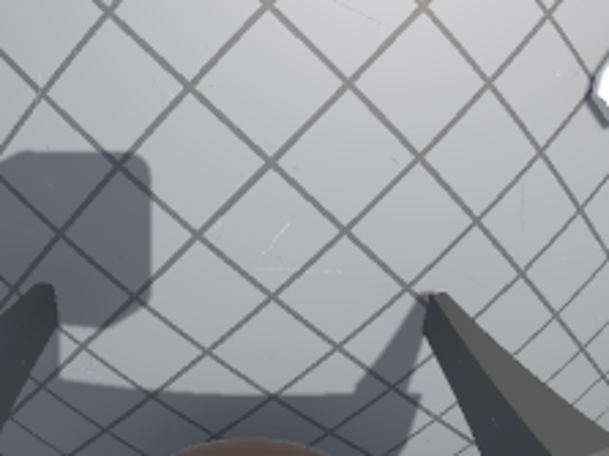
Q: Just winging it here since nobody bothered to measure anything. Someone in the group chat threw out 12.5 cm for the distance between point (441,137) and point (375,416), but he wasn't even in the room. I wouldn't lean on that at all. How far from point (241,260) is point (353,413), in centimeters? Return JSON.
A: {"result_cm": 7.3}
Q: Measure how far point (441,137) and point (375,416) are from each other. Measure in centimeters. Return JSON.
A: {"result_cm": 10}
